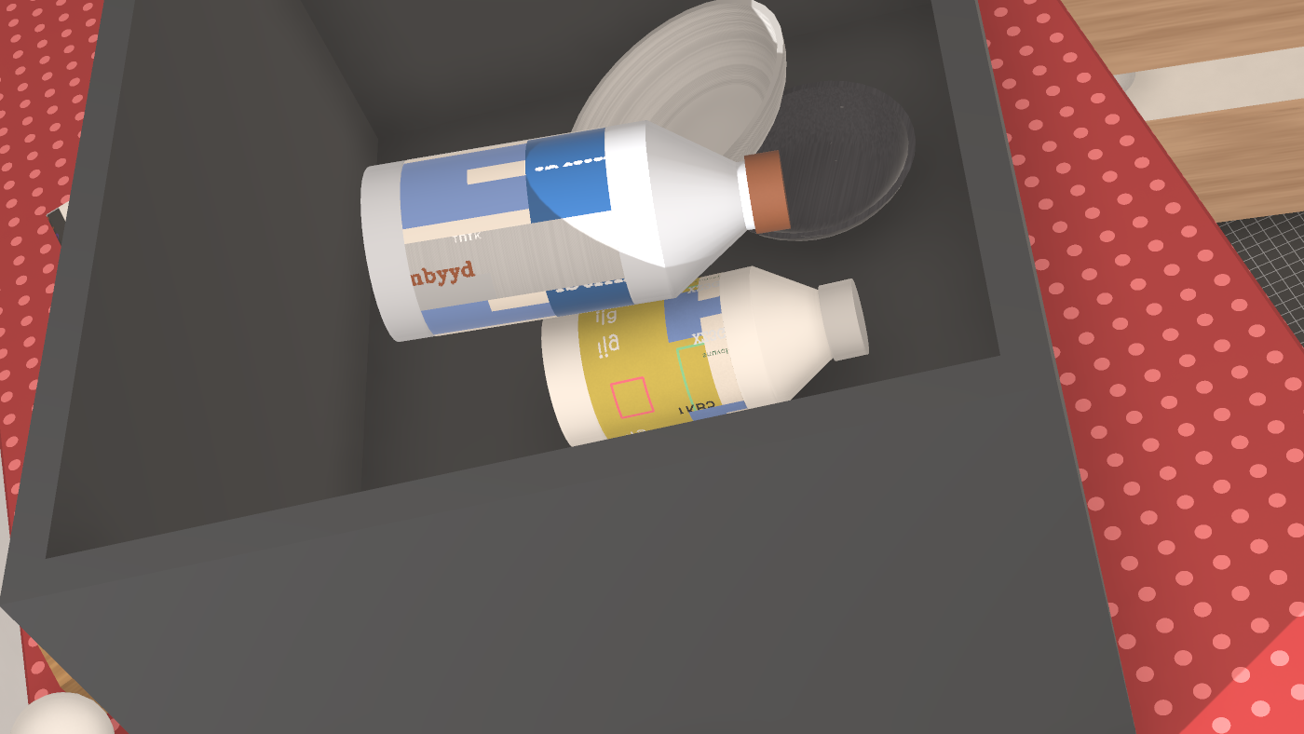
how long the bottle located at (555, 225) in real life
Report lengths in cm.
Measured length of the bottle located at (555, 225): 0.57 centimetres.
About 15.6 centimetres, going by the photo. Is 0.57 centimetres a typo?
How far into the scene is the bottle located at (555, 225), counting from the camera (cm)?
76.5 centimetres
